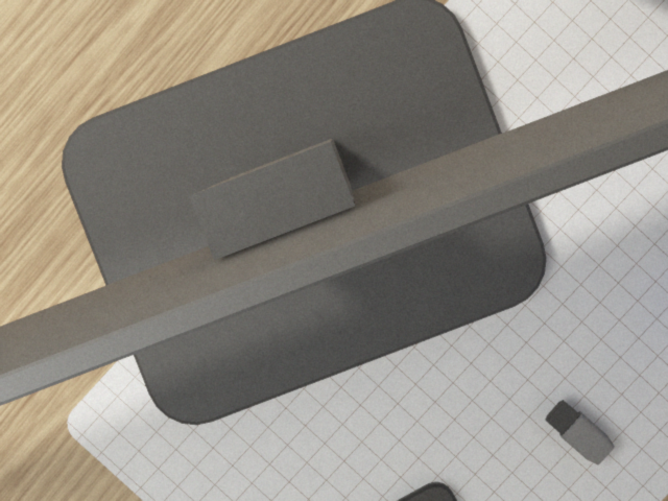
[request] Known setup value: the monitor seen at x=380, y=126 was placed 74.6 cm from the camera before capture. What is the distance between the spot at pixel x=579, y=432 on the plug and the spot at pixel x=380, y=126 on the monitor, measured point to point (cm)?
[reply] 15.6
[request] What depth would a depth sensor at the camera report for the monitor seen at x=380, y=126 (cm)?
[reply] 74.6
